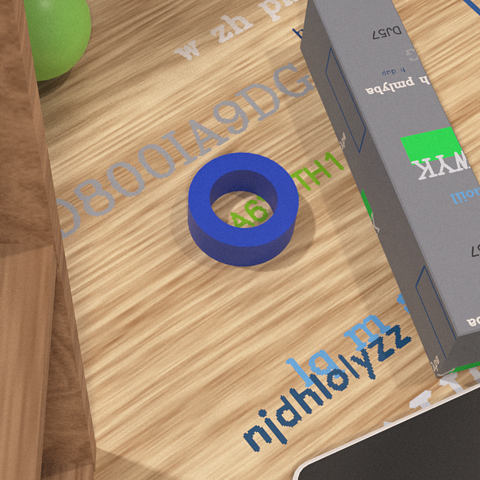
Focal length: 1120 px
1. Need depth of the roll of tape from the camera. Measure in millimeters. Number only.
536
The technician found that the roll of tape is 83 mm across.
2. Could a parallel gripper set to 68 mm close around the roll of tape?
No.
